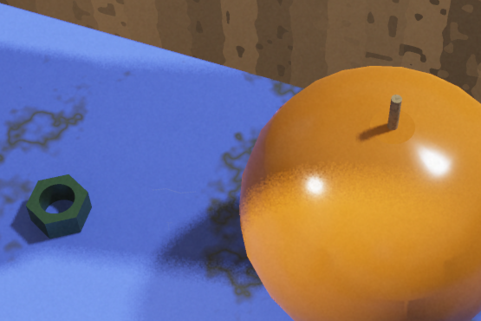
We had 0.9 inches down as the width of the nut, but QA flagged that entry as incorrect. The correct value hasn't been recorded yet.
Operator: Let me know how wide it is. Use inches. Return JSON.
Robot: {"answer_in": 0.7}
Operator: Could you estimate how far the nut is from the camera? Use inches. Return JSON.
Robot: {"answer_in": 12.1}
